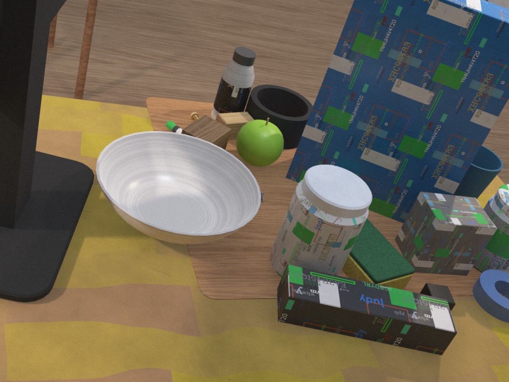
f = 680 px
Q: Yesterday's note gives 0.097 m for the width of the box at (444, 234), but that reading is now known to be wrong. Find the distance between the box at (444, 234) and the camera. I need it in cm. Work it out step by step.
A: Physical size ~ 9.6 cm
Endpoints: (408, 215), (480, 254)
Apparent size = sqrt((480 - 408)**2 + (254 - 215)**2) = 82 px
Depth = focal length * physical size / apparent size = 680 * 9.6 / 82 = 79.6 cm
